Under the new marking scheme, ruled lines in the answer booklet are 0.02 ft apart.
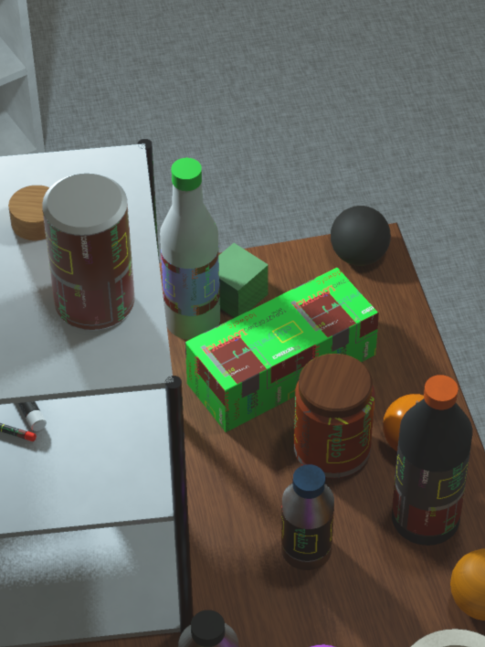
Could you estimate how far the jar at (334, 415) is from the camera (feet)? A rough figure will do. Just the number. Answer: 6
